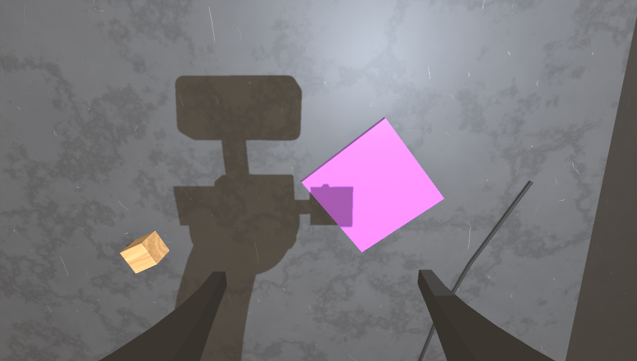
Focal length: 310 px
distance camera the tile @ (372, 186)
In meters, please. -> 0.314
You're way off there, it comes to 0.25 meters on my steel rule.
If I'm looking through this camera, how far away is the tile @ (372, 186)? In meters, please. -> 0.25
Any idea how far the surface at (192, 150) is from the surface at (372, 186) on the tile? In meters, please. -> 0.152
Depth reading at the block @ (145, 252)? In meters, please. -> 0.262
